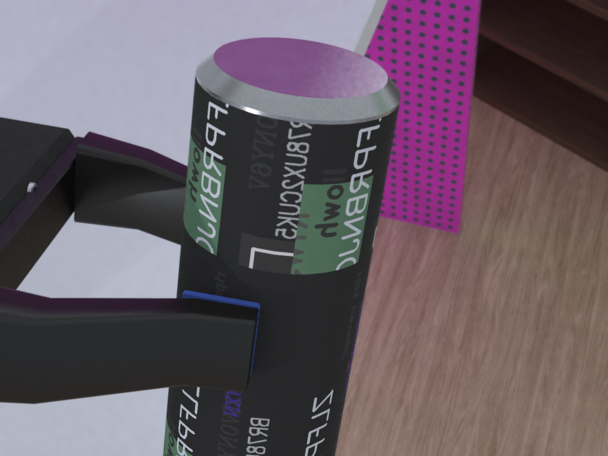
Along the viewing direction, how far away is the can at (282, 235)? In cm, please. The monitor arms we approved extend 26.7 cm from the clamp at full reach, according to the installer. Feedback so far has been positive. 25.5
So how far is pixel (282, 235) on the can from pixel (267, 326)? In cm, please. 2.7
